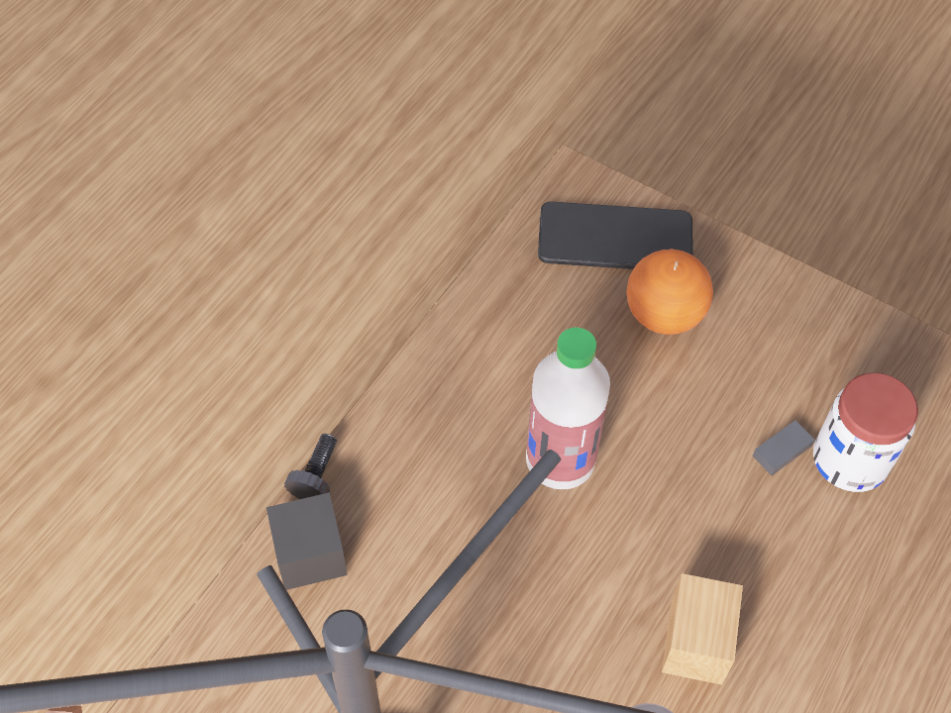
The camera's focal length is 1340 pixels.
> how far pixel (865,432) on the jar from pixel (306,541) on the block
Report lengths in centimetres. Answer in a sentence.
It comes to 46.6cm.
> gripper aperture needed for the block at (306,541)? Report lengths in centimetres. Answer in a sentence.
That'd be about 5.2cm.
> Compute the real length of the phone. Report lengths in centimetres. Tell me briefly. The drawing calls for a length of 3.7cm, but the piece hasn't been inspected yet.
15cm or so.
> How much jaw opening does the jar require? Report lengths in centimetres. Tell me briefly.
Probably around 6.6cm.
